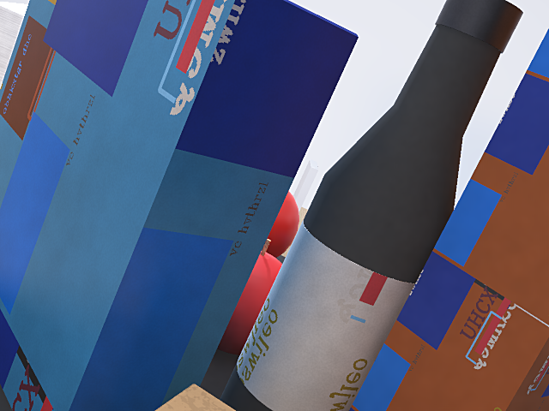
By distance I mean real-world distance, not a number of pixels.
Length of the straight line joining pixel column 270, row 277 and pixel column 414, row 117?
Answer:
around 152 millimetres
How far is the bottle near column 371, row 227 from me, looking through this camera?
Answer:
around 271 millimetres
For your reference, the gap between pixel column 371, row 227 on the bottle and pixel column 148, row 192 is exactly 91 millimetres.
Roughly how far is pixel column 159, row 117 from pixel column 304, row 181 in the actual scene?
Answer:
around 3114 millimetres
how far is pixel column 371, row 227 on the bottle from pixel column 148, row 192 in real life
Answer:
91 millimetres
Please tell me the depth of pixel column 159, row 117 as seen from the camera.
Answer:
around 237 millimetres
